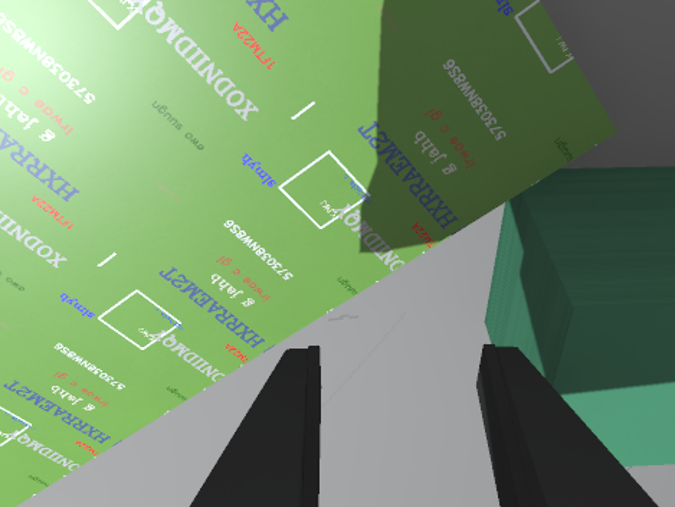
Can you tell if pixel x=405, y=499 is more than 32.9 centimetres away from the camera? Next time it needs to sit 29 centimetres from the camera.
no
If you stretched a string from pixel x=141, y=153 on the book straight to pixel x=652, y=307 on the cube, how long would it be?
8.9 centimetres
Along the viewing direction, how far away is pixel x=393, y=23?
11.2 centimetres
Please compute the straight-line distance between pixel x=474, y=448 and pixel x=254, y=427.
11.3 centimetres
